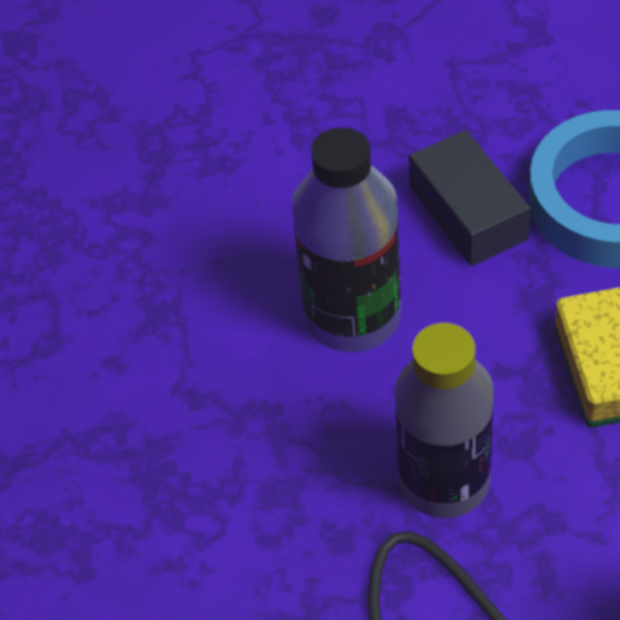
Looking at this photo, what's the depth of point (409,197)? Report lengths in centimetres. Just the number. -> 107.6
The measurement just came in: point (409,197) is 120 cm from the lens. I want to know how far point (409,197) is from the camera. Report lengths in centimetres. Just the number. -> 120
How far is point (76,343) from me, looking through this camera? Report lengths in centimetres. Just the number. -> 114.6
